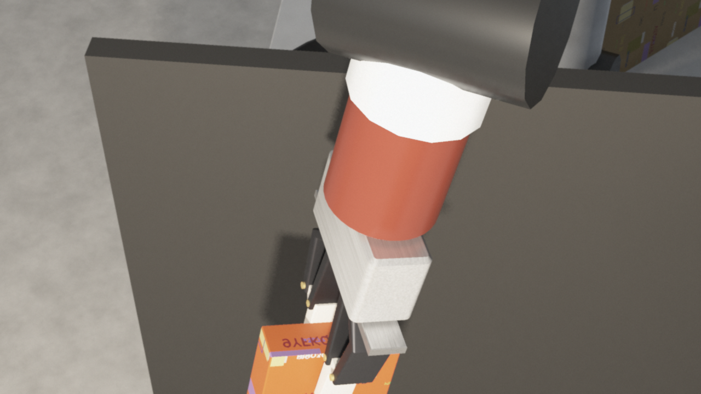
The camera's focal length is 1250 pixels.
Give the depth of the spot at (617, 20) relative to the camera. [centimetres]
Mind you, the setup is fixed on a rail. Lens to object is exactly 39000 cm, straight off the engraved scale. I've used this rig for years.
That 39000 cm doesn't fit this picture. I'd estimate 140.5 cm.
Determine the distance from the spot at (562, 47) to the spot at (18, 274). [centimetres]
165.3 cm.
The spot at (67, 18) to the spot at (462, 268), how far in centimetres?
186.1 cm.
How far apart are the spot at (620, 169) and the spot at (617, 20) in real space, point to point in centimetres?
60.2 cm.
